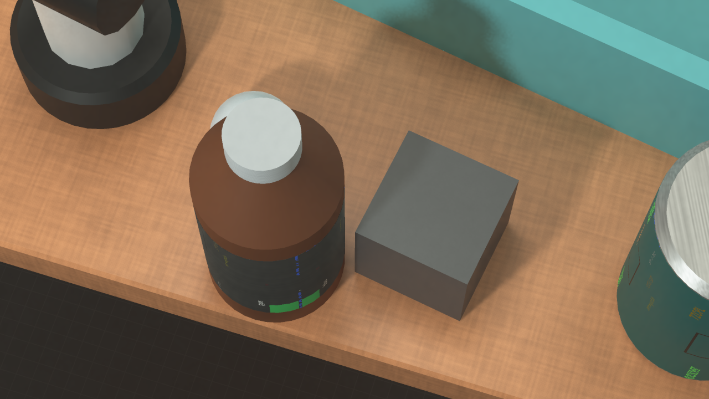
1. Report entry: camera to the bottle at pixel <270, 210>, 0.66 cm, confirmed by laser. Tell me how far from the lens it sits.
0.66 cm can't be right. It looks like about 0.66 metres.
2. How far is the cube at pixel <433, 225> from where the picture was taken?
0.724 metres
